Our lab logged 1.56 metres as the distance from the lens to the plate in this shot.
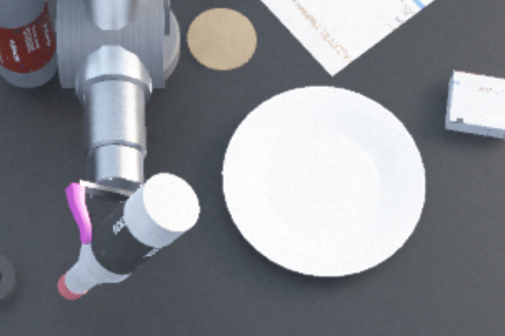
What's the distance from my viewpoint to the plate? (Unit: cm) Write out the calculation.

Depth = 156.0 cm, as given
No estimate is needed, so the answer is 156.0 cm.
